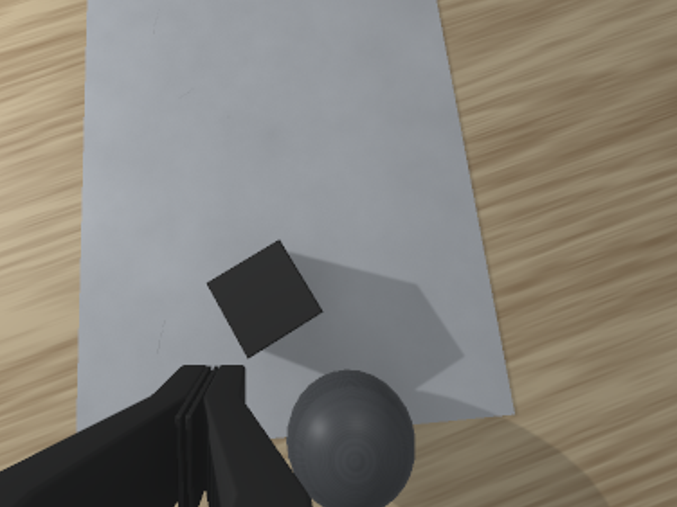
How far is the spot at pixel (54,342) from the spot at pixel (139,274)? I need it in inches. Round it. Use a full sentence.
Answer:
A string stretched from the spot at pixel (54,342) to the spot at pixel (139,274) would measure 3 inches.
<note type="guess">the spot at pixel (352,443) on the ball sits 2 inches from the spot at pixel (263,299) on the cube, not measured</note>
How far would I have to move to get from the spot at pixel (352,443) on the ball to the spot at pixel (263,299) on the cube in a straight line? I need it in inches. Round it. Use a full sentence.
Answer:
Measured in 3D, the distance from the spot at pixel (352,443) on the ball to the spot at pixel (263,299) on the cube is 3 inches.
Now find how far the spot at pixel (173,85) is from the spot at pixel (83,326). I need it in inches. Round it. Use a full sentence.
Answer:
The vector from the spot at pixel (83,326) to the spot at pixel (173,85) has a length of 7 inches.
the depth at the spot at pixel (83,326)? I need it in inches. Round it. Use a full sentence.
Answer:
The distance from the camera to the spot at pixel (83,326) is 10 inches.
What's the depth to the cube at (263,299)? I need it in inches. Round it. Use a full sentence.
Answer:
The range from the camera to the cube at (263,299) is 8 inches.
